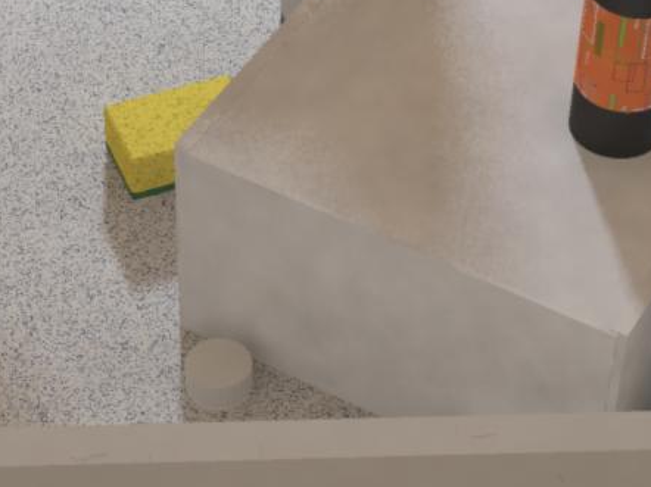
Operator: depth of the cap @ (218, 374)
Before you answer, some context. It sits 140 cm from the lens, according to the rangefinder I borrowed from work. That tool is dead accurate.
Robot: 140 cm
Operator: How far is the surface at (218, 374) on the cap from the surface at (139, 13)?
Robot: 35 cm
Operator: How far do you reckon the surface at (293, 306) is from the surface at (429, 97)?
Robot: 14 cm
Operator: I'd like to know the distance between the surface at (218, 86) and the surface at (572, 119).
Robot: 28 cm
